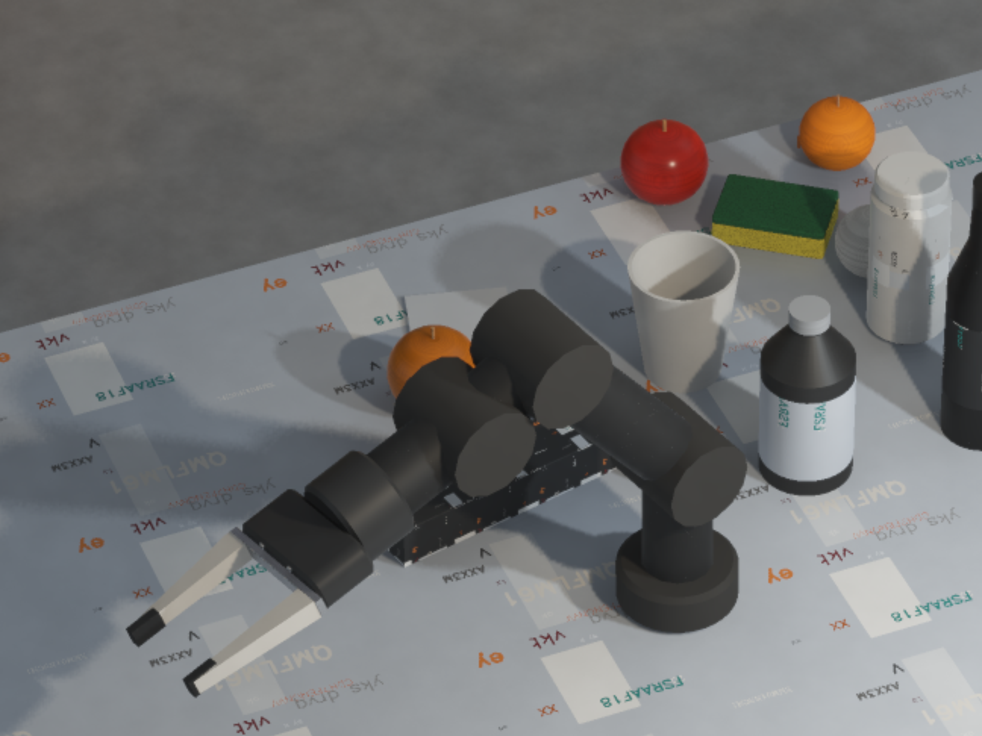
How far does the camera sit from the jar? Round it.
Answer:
396 cm.
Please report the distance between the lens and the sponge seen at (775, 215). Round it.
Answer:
412 cm.
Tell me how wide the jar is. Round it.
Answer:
6 cm.
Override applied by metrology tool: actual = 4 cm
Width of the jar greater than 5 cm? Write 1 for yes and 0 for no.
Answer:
0
